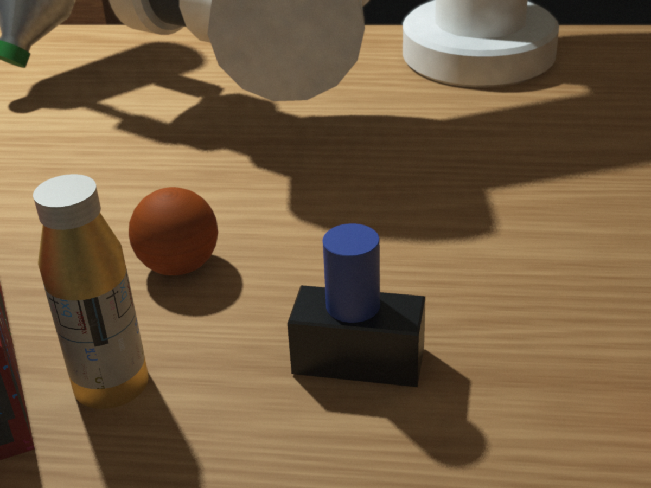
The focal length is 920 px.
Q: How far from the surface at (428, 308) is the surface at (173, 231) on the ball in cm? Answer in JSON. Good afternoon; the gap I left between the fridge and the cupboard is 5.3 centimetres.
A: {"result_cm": 16.3}
